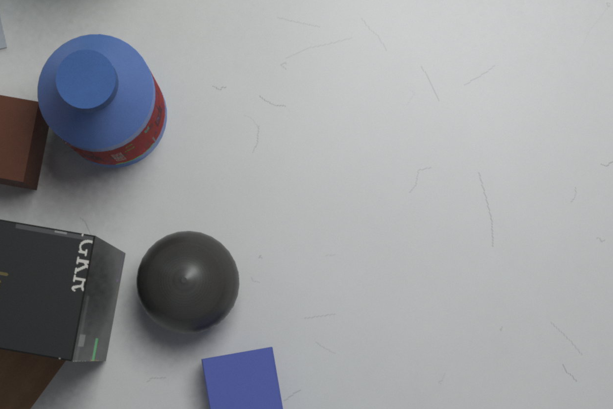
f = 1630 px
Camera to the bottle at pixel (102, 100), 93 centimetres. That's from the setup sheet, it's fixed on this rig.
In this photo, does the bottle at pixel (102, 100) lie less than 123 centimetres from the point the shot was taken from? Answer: yep
